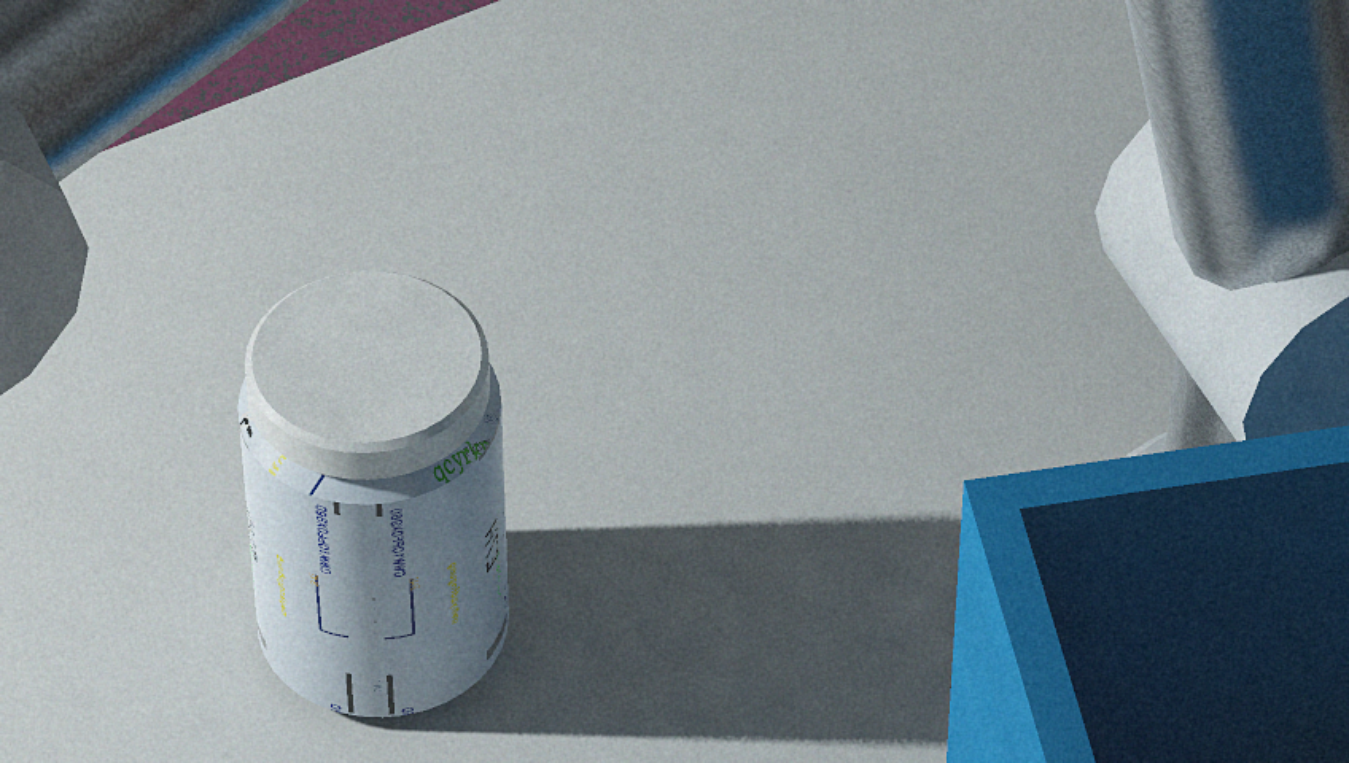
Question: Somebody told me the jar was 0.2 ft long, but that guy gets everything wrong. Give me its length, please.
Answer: 0.4 ft

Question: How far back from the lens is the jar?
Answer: 4.8 ft

